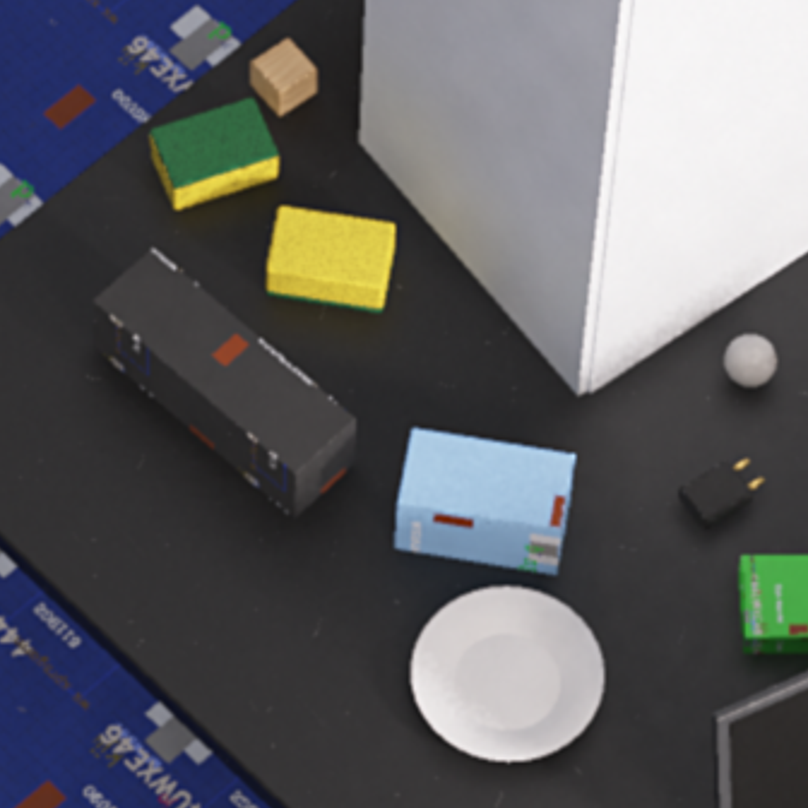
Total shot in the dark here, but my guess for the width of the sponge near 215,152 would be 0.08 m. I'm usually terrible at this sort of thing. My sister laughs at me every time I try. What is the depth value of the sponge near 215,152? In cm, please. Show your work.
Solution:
Actual span ≈ 8.9 cm
Edges: (159, 170), (267, 136)
Span in the image = √((267 - 159)² + (170 - 136)²) = 113 px
Focal length ≈ 5920 px
Depth = focal length × actual span / span in the image = 5920 × 8.9 / 113 = 466.3 cm
